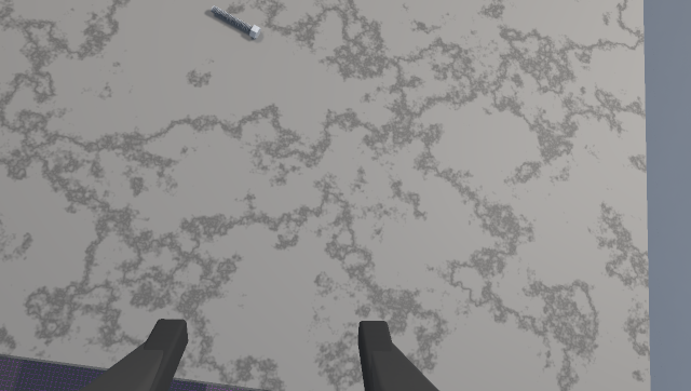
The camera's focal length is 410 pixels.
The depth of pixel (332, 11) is 35 centimetres.
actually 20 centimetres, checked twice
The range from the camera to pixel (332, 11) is 20 centimetres.
